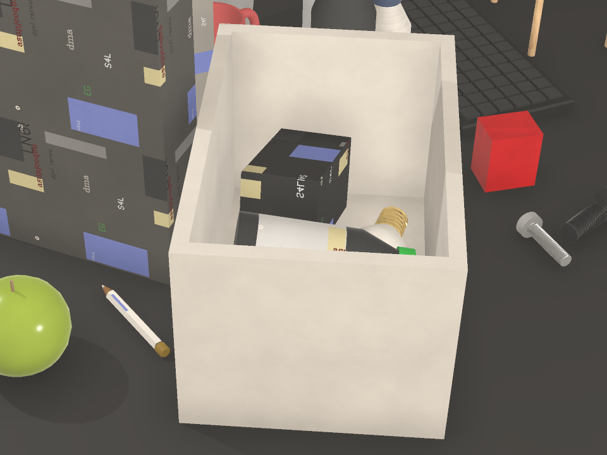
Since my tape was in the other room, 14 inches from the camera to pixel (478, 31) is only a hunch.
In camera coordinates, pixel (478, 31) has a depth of 54.1 inches.
